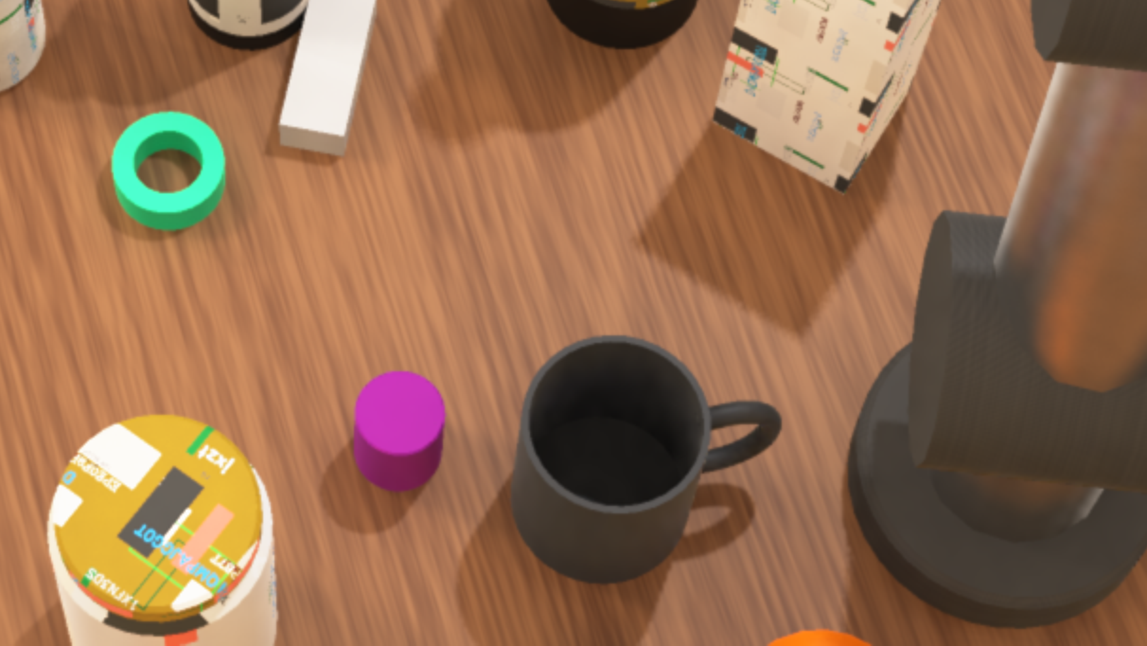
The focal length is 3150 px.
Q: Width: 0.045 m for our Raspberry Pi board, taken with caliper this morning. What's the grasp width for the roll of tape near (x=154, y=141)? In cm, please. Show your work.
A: Distance: about 143.4 cm
Opposite edges: (113, 178), (224, 163)
Apparent size = sqrt((224 - 113)^2 + (178 - 163)^2) = 112 px
Actual size = distance * apparent size / focal length = 143.4 * 112 / 3150 = 5.1 cm
